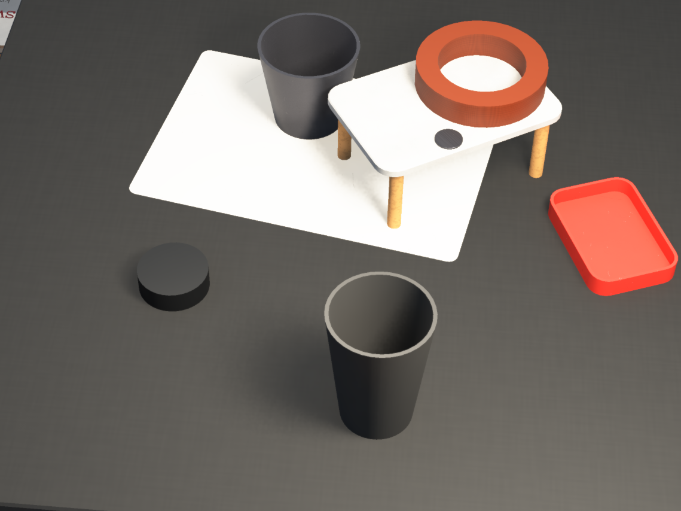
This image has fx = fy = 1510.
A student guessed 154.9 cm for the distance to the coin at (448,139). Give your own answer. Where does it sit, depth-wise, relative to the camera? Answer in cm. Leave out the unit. 126
